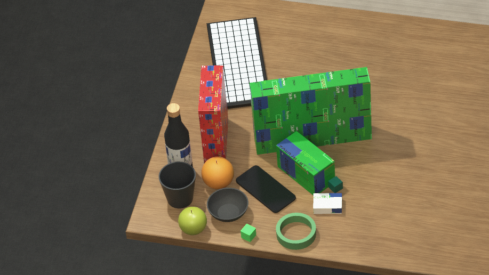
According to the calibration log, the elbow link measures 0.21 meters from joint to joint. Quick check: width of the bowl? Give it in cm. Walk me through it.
Distance from the camera ≈ 527.3 cm
Endpoints: (206, 204), (248, 204)
Apparent size = 248 - 206 = 42 px
Focal length ≈ 2200 px
True size = distance from the camera · apparent size / focal length = 527.3 · 42 / 2200 = 10.1 cm
